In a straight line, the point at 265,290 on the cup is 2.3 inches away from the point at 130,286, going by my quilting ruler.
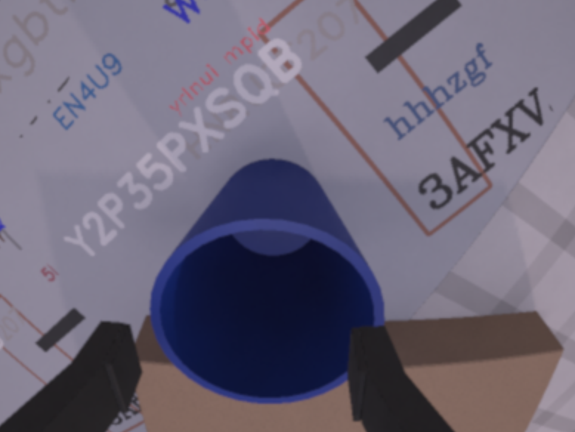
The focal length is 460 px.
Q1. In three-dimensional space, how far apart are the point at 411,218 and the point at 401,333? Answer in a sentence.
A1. The direct distance between the point at 411,218 and the point at 401,333 works out to 1.8 inches.

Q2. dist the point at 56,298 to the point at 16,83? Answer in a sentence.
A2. Going straight from the point at 56,298 to the point at 16,83 covers 3.4 inches.

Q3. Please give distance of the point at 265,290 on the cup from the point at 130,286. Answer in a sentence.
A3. Measured in 3D, the distance from the point at 265,290 on the cup to the point at 130,286 is 2.3 inches.

